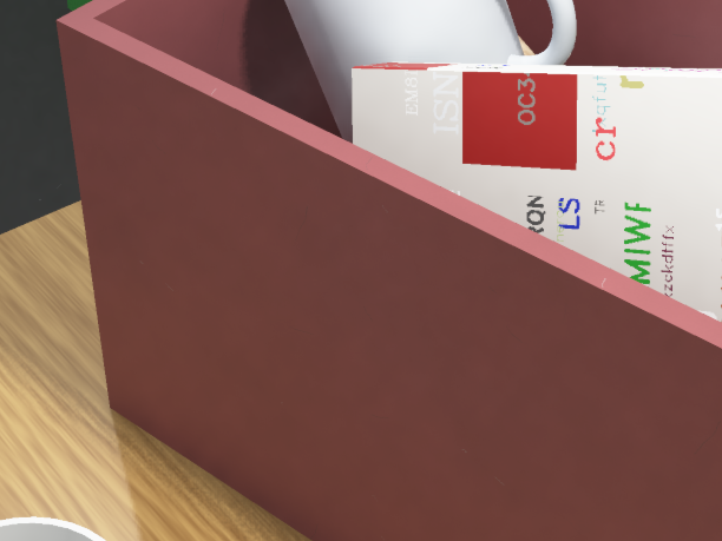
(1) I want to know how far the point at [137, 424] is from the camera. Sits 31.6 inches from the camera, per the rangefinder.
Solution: 31.6 inches
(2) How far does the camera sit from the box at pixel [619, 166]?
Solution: 24.3 inches
